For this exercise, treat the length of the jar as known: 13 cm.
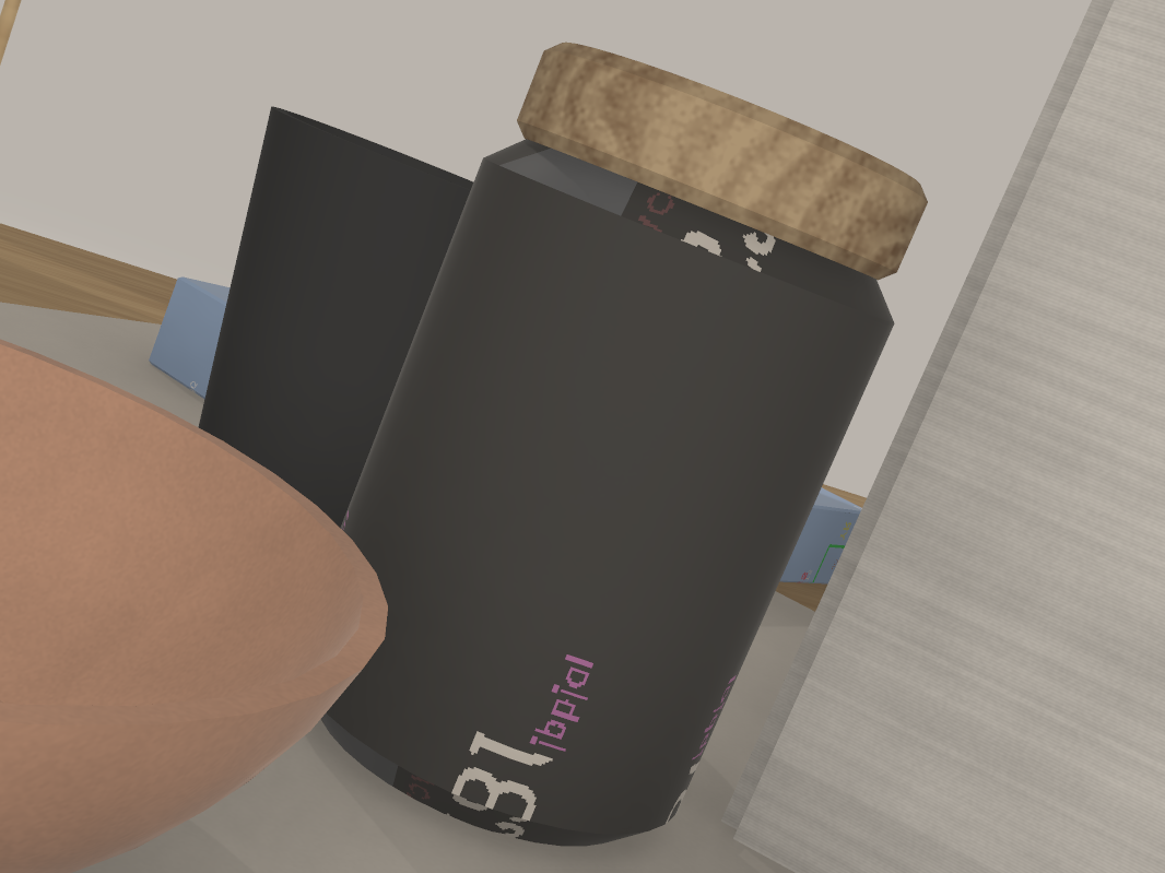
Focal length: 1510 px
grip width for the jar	8 cm
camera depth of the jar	25 cm
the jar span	13 cm
